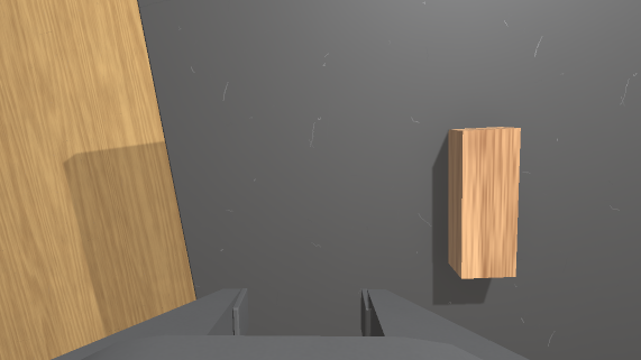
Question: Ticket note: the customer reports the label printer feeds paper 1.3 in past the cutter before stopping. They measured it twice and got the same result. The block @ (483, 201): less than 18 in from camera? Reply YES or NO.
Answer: YES

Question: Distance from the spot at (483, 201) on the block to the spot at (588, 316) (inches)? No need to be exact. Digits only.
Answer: 8

